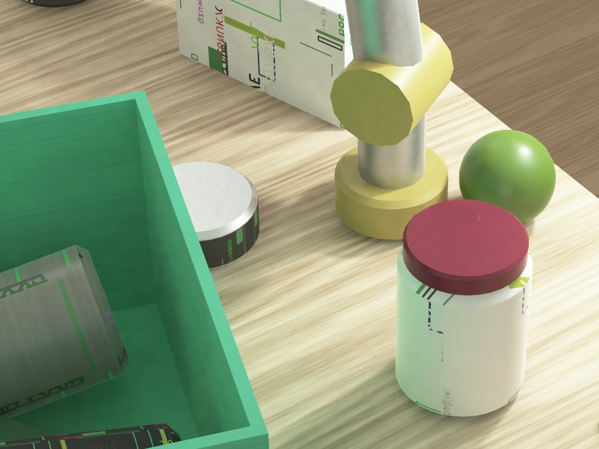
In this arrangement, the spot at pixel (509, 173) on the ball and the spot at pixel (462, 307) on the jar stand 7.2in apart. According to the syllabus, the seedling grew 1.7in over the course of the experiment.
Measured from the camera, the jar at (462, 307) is 40.4in away.
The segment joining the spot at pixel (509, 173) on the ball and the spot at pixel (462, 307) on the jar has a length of 7.2in.
